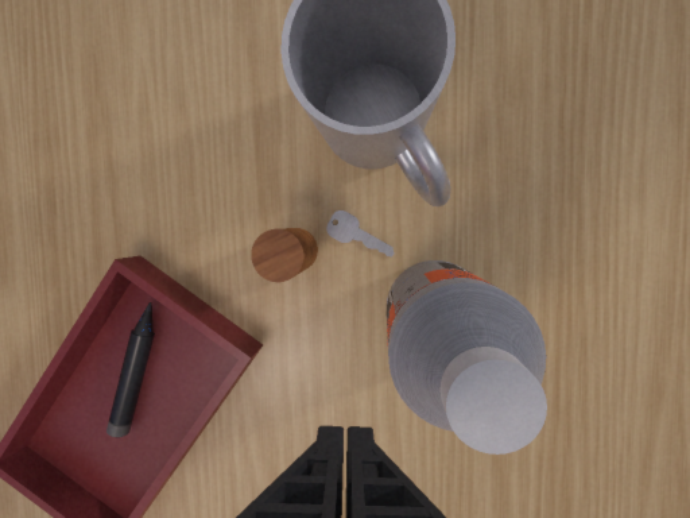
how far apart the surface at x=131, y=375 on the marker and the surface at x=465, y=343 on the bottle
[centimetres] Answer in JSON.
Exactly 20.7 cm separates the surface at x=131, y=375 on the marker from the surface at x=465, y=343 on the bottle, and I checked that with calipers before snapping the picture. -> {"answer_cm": 20.7}
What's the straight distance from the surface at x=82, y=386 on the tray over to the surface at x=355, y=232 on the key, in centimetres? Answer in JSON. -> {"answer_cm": 20}
